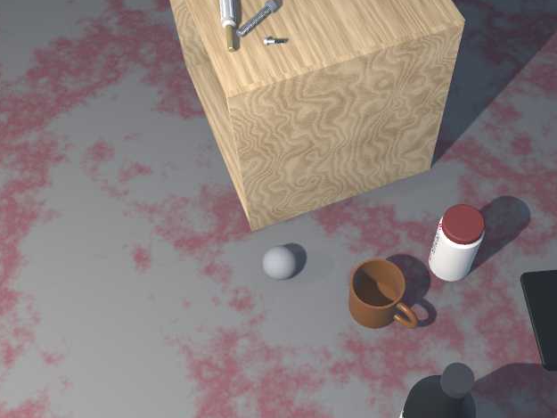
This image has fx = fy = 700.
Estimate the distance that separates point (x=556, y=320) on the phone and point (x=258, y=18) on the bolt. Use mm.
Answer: Roughly 588 mm in a straight line.
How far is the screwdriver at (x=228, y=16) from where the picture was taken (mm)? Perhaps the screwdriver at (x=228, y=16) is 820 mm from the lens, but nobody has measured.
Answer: Somewhere near 858 mm.
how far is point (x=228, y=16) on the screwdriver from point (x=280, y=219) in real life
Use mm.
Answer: roughly 350 mm
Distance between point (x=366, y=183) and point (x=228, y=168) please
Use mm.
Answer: About 226 mm, straight-line.
